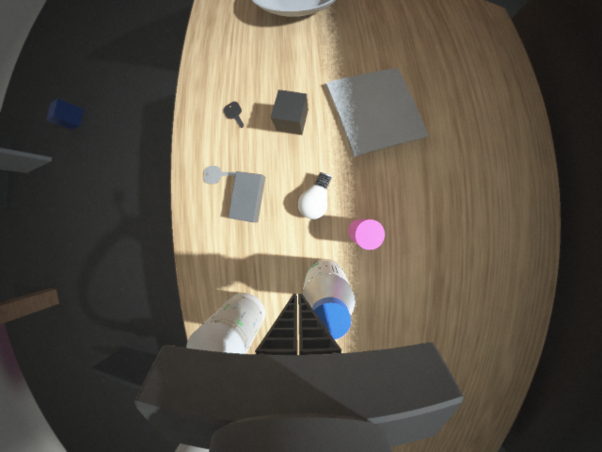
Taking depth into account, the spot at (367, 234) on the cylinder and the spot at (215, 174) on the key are 198 millimeters apart.
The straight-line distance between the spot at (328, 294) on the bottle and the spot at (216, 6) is 472 millimeters.
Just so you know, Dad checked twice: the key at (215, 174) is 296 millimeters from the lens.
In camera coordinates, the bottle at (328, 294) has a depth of 183 millimeters.
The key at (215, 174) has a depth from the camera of 296 millimeters.
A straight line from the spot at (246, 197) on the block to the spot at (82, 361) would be 2427 millimeters long.
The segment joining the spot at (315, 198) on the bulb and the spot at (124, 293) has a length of 1564 millimeters.
